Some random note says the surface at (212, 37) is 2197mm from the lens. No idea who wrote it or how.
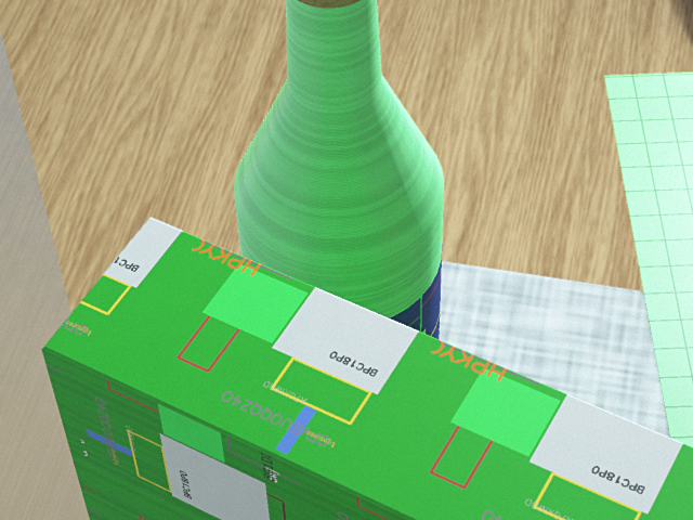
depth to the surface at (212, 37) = 2168mm.
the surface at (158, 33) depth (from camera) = 2176mm.
